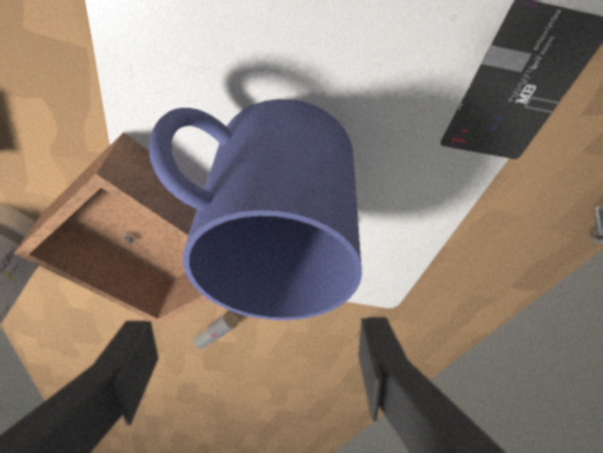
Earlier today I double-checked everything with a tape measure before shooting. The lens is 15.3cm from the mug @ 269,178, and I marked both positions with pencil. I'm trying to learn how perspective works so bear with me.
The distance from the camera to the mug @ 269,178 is 15.3cm.
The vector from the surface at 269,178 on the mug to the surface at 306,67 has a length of 6.6cm.
